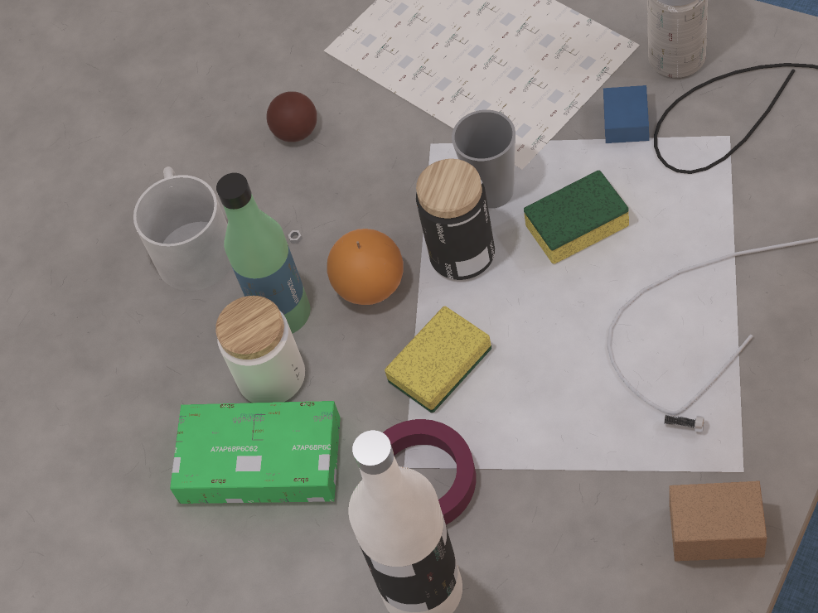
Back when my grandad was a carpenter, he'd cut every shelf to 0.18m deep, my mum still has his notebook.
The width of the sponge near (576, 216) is 0.07m.
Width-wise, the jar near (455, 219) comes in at 0.07m.
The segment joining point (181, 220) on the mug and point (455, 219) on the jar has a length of 0.34m.
